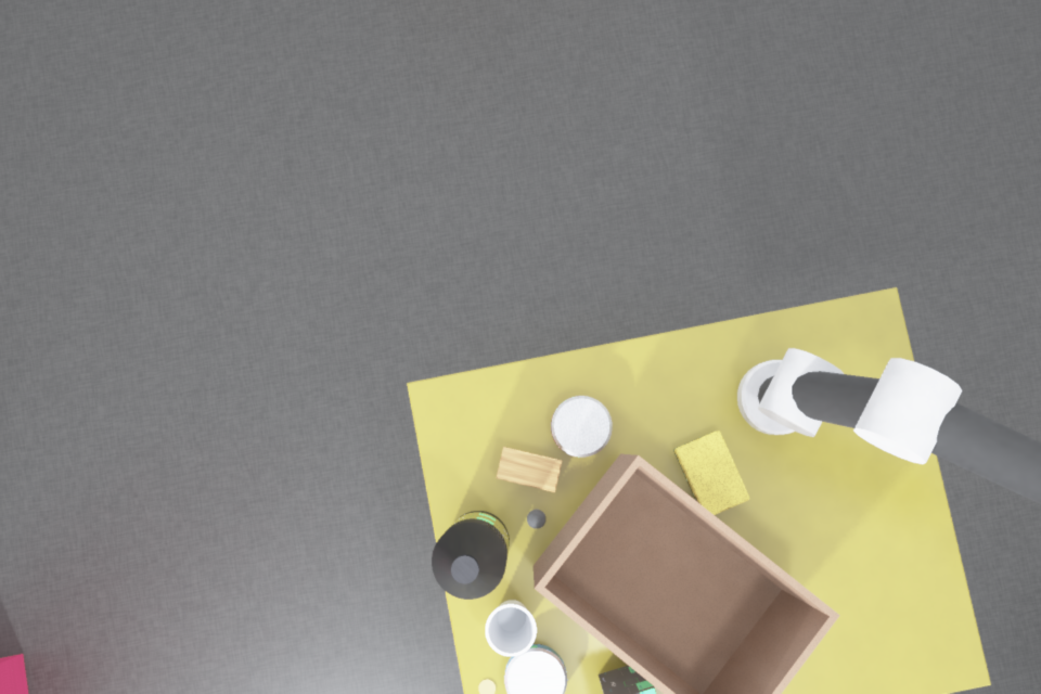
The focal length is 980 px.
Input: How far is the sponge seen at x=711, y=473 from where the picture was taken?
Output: 135.8 cm
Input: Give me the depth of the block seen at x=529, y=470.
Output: 134.6 cm
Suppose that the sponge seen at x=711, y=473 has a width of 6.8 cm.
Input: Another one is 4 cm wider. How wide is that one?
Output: 10.8 cm
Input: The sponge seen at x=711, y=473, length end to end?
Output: 10.6 cm
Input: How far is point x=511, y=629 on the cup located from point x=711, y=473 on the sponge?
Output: 35.3 cm
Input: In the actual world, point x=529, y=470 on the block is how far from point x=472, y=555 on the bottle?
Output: 27.6 cm
